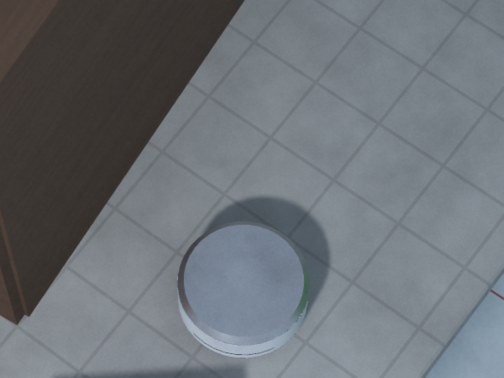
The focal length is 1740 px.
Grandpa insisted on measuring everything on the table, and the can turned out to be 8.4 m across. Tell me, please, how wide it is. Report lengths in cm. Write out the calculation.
8.4 m can't be right, so I'll go by the picture.
Distance ≈ 111.4 cm
Edge pixels: (178, 289), (309, 289)
Size in the image = 309 − 178 = 131 px
Actual size = distance × size in the image / focal length = 111.4 × 131 / 1740 = 8.4 cm
